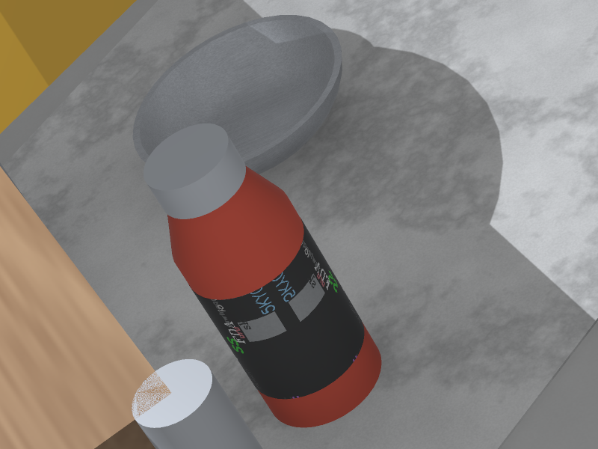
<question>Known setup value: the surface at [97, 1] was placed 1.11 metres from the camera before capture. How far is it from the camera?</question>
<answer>1.11 metres</answer>
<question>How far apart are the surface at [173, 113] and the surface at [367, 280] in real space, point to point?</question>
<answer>0.113 metres</answer>
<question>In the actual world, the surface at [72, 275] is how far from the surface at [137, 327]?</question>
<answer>0.308 metres</answer>
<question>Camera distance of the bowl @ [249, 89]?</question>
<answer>0.745 metres</answer>
